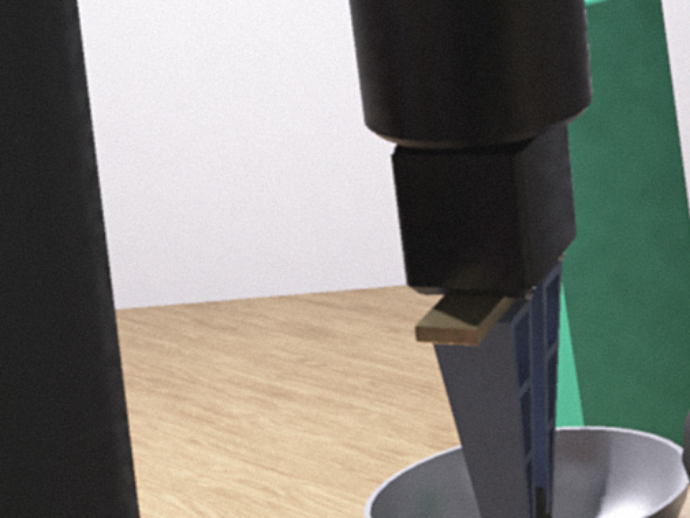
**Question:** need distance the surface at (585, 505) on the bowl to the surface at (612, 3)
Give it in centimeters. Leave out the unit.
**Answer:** 158.7

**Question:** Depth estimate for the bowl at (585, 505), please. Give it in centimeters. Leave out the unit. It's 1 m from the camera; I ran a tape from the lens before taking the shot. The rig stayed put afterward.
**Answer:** 100

